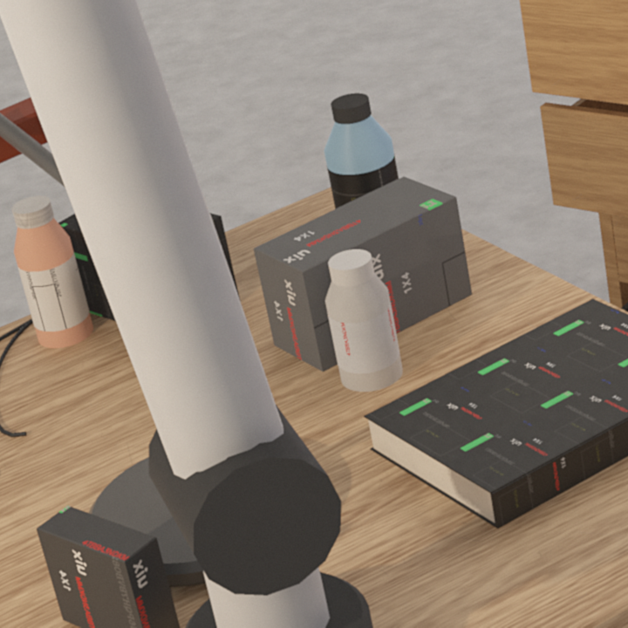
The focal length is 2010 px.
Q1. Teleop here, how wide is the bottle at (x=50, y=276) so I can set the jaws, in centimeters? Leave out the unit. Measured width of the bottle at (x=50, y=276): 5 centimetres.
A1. 5

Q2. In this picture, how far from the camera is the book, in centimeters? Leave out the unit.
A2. 149

